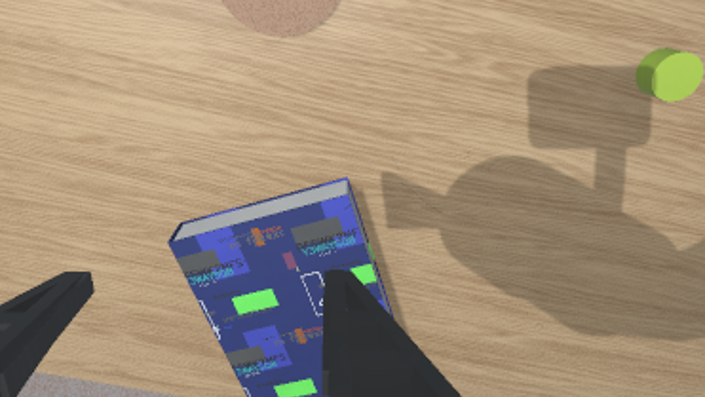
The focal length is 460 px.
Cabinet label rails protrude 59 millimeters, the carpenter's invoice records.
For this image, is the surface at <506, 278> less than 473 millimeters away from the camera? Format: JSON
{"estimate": true}
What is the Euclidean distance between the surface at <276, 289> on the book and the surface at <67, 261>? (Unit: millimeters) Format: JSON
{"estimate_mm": 186}
